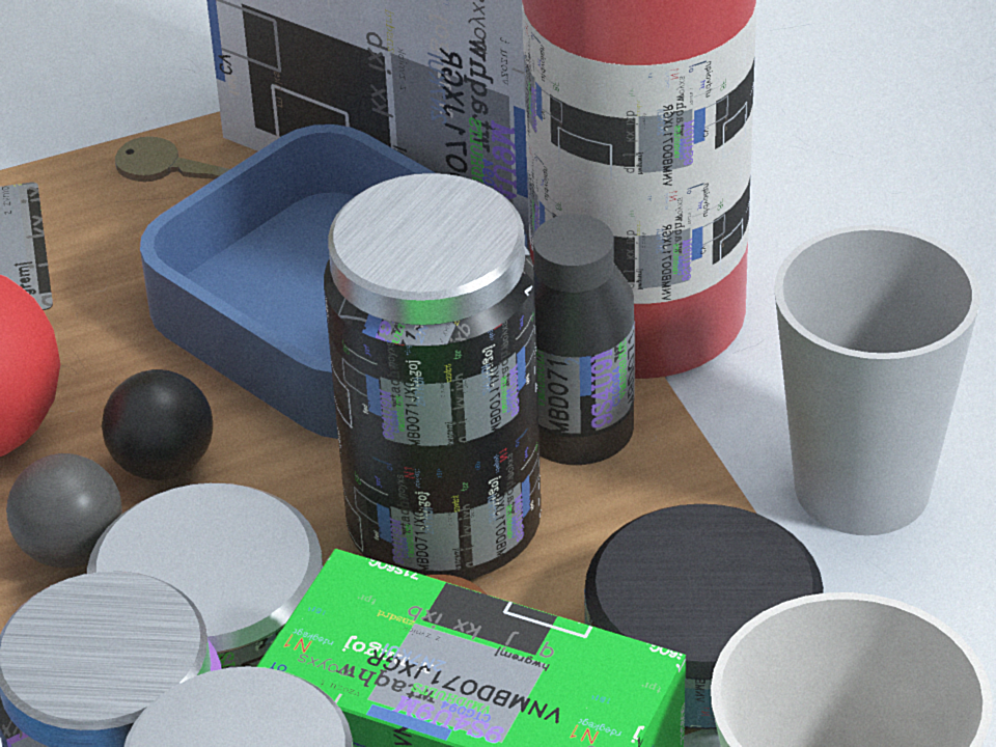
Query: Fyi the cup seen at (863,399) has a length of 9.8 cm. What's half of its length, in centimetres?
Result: 4.9 cm
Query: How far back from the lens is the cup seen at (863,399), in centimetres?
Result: 87.2 cm
